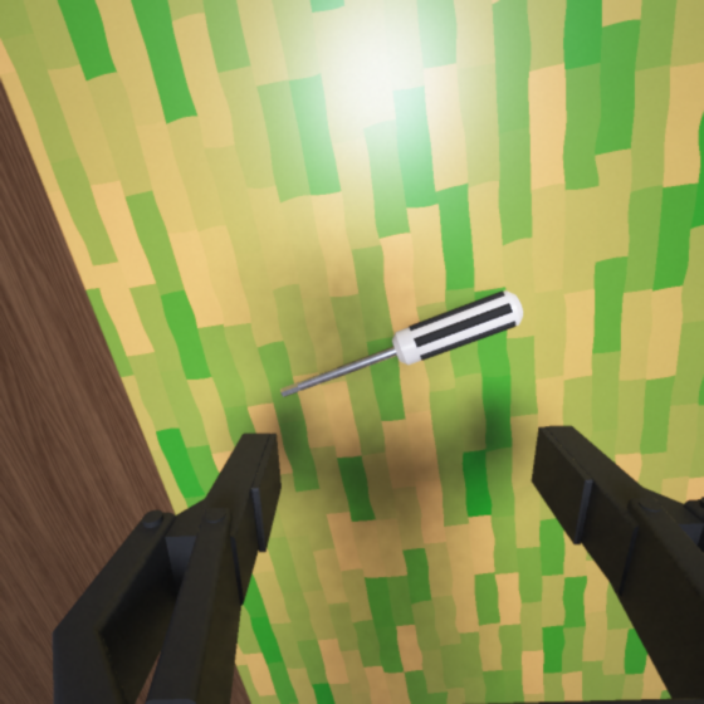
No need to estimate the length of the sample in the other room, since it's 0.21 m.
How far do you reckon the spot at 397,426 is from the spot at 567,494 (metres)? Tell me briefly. The distance from the spot at 397,426 to the spot at 567,494 is 0.117 m.
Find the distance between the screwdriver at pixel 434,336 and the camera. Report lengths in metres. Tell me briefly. Measured from the camera, the screwdriver at pixel 434,336 is 0.195 m away.
